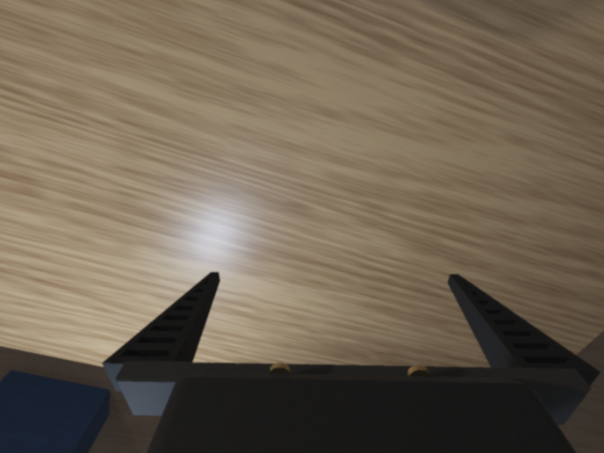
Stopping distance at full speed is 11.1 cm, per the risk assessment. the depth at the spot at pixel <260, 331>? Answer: about 37.5 cm
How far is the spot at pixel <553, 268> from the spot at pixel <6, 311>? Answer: about 62.8 cm
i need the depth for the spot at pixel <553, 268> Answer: about 32.1 cm
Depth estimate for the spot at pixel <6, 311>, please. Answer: about 36.5 cm
